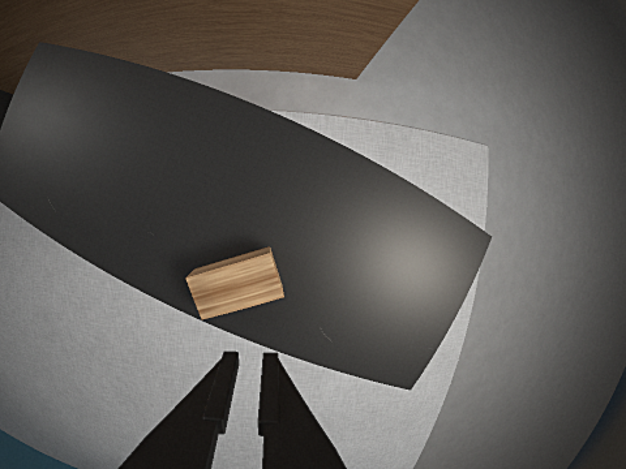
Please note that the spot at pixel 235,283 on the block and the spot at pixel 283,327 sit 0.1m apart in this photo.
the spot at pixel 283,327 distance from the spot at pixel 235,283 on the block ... 0.1m
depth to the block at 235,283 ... 0.291m
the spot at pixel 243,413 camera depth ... 0.361m
